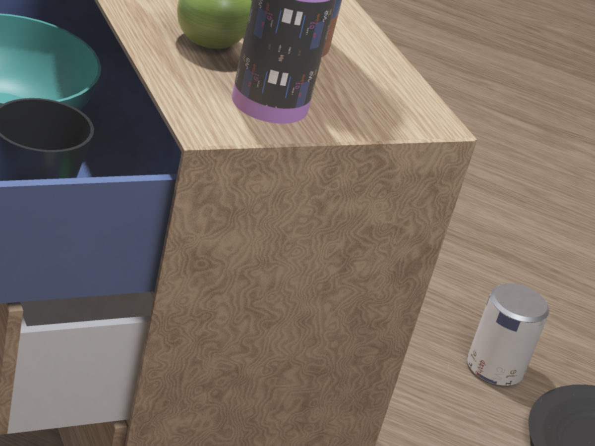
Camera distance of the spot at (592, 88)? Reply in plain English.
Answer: It's 245.1 centimetres away.
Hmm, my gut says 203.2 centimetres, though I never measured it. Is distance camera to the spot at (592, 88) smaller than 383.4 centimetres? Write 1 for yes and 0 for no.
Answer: 1
